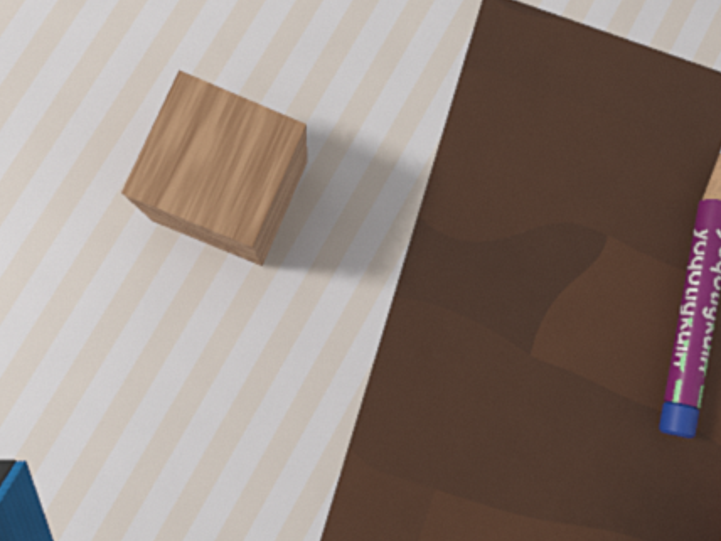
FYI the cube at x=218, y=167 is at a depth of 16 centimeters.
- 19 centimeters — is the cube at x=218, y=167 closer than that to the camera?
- yes
